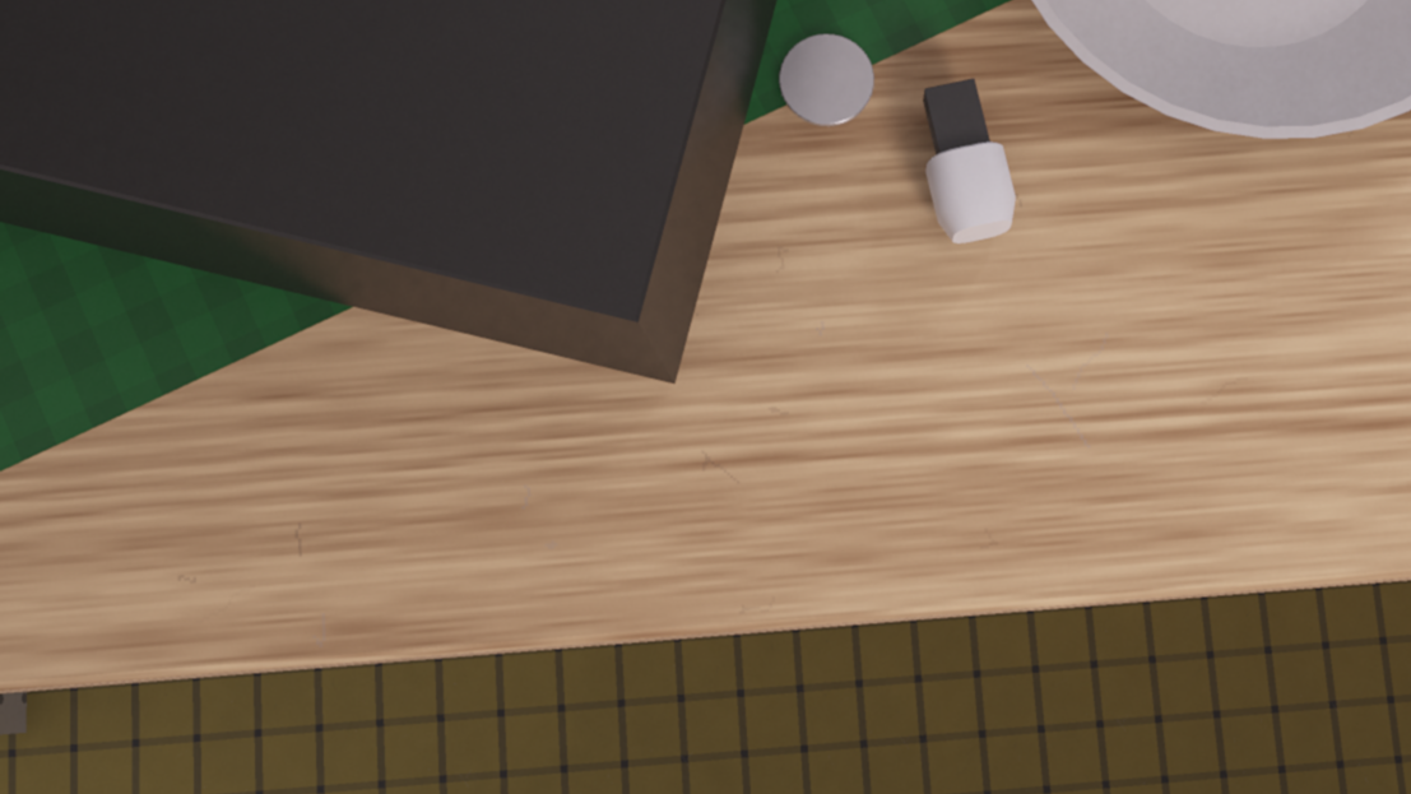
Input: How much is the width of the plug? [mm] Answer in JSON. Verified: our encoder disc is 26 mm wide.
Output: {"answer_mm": 20}
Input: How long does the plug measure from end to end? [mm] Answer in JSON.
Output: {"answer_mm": 40}
